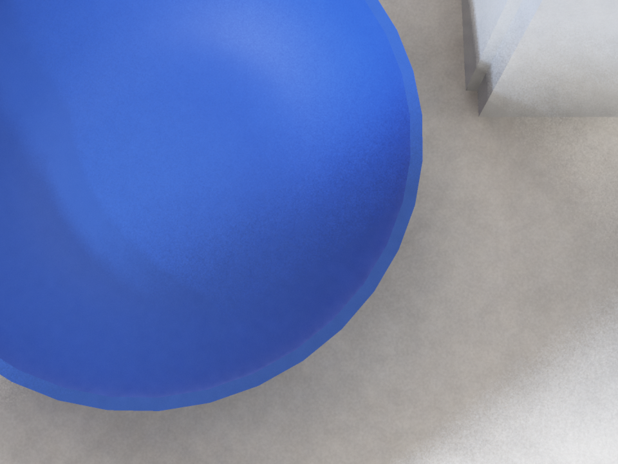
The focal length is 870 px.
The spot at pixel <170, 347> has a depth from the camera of 23 cm.
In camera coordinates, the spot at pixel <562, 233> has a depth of 25 cm.
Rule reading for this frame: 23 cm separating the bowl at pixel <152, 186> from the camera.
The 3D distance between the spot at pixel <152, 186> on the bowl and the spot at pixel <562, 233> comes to 11 cm.
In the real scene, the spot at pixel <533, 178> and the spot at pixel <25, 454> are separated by 15 cm, point to point.
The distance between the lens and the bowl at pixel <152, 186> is 23 cm.
